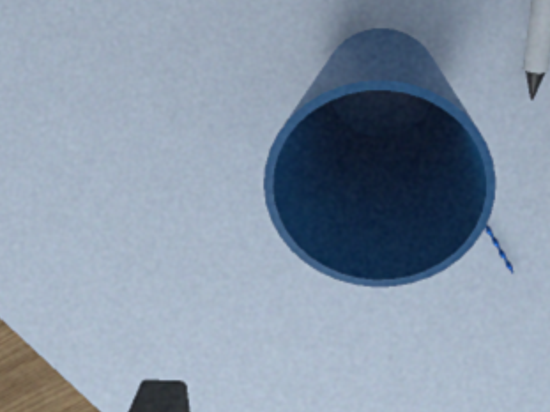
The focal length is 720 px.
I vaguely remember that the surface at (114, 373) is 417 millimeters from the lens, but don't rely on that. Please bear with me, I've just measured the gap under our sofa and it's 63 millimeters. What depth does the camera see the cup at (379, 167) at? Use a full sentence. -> The distance from the camera to the cup at (379, 167) is 303 millimeters.
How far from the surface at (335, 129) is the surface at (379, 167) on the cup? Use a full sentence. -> The distance from the surface at (379, 167) on the cup to the surface at (335, 129) is 26 millimeters.
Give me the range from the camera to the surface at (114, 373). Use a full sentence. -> Along the camera's viewing axis, the surface at (114, 373) is 419 millimeters out.
